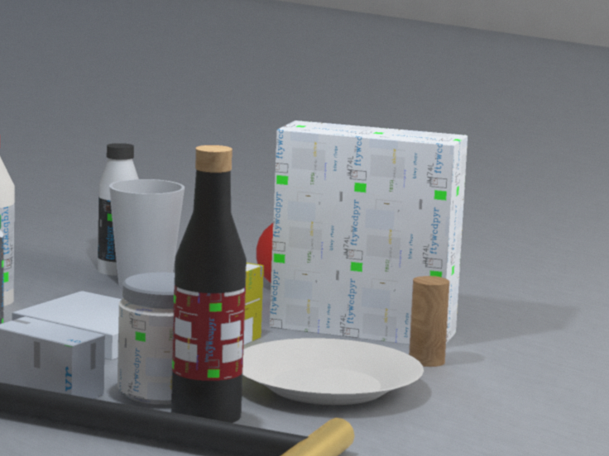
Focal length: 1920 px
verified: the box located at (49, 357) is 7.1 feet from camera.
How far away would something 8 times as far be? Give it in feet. 56.8
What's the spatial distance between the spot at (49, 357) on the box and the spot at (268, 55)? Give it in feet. 10.1
